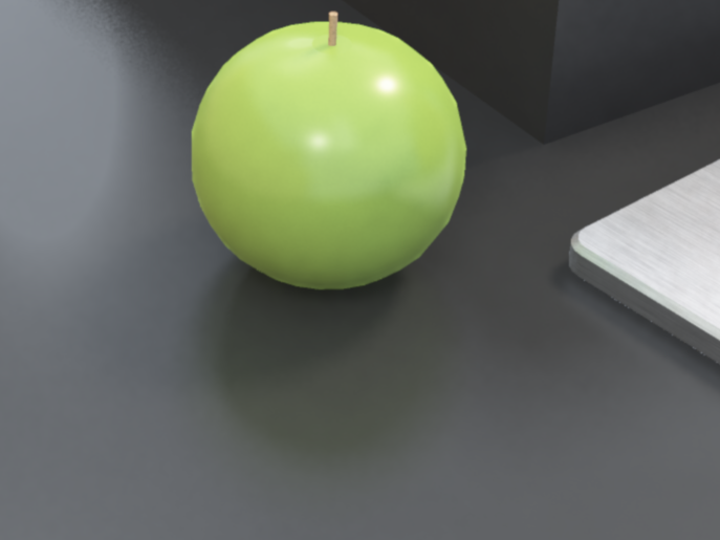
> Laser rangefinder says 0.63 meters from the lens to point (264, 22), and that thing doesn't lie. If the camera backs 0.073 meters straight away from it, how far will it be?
0.703 meters
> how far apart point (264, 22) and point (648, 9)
0.112 meters
